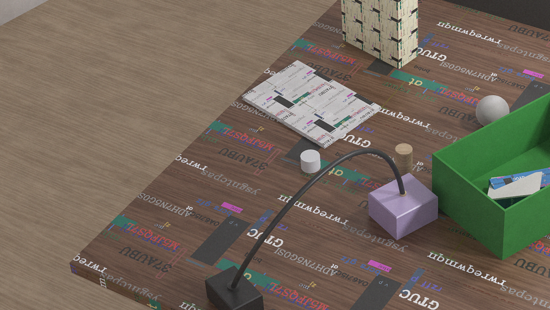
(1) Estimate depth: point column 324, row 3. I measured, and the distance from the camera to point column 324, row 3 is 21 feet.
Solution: 21 feet
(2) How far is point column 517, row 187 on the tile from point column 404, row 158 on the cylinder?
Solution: 1 foot
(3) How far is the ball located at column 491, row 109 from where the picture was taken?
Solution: 12.2 feet
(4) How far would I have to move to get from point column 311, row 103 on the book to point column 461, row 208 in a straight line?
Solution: 2 feet
